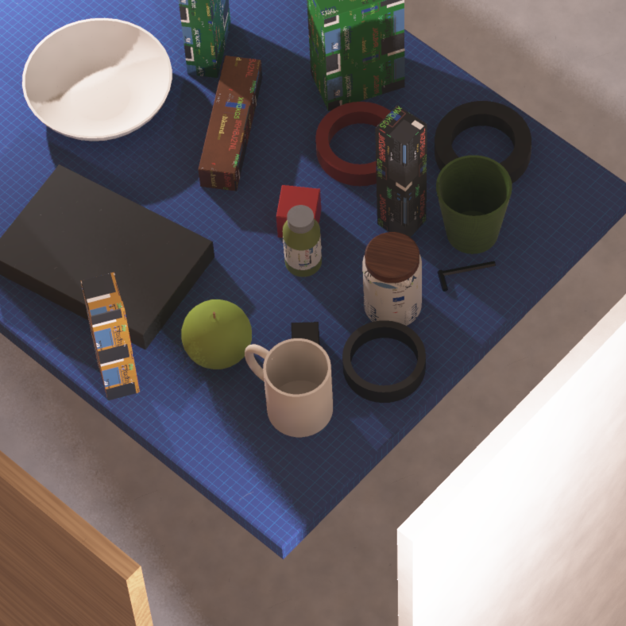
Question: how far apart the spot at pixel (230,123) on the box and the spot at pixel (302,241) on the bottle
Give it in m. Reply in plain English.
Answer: They're about 0.21 m apart.

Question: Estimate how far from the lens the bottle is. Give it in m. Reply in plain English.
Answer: Approximately 2.89 m.

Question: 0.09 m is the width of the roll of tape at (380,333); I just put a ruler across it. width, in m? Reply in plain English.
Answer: It's 0.09 m.

